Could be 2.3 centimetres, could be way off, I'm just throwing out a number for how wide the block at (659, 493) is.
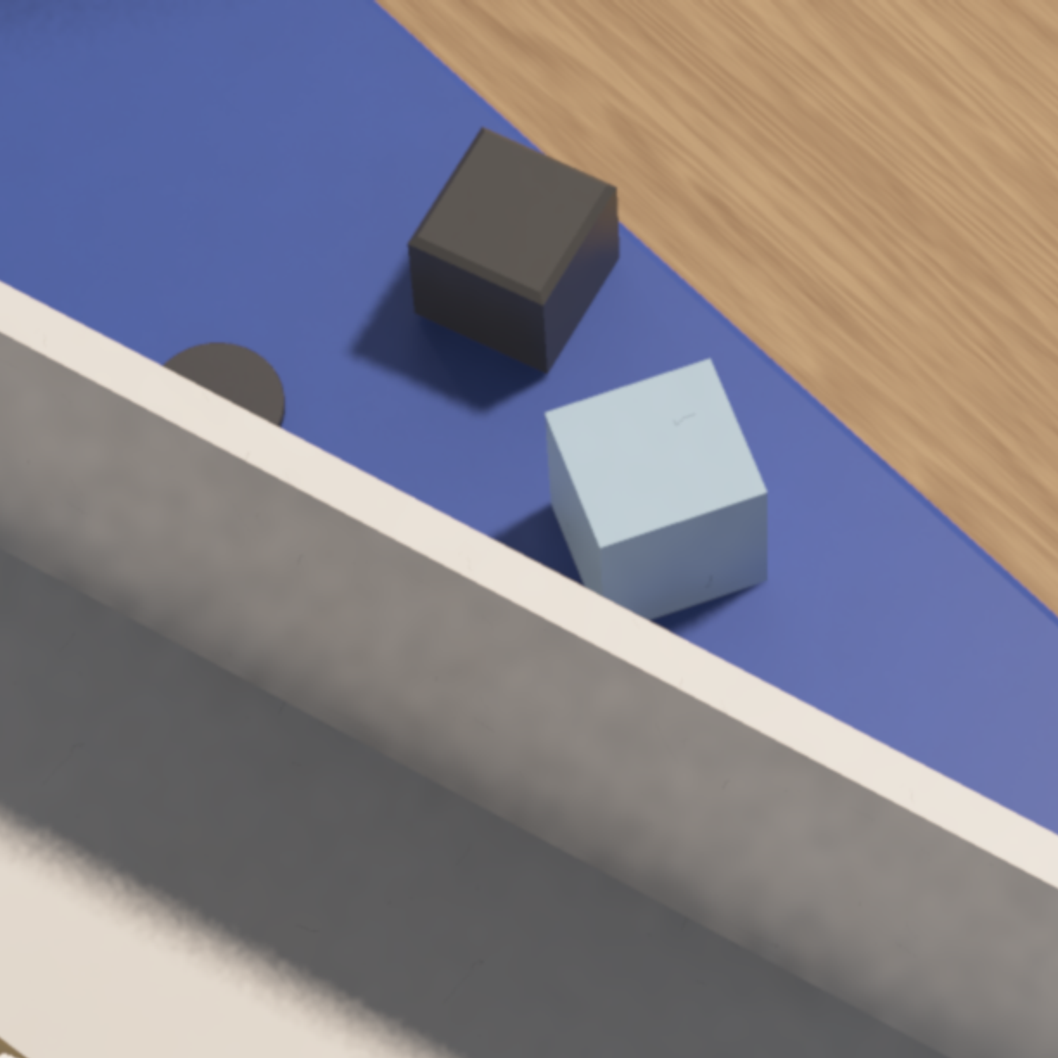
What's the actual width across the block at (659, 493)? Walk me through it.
Depth ~ 88.0 cm
Endpoints: (563, 527), (755, 463)
Apparent size = sqrt((755 - 563)**2 + (527 - 463)**2) = 202 px
Focal length ~ 6150 px
Real size = depth * apparent size / focal length = 88.0 * 202 / 6150 = 2.9 cm
